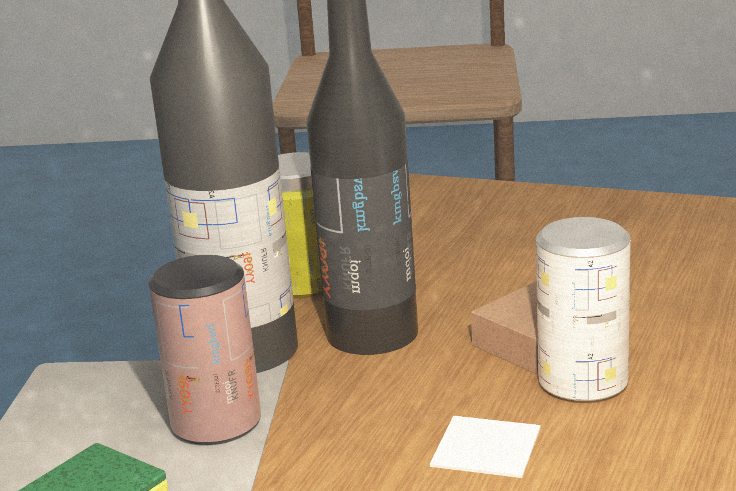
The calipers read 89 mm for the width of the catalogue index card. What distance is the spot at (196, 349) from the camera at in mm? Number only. 832
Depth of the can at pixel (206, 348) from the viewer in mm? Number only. 832
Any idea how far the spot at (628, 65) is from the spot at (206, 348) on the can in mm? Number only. 2724
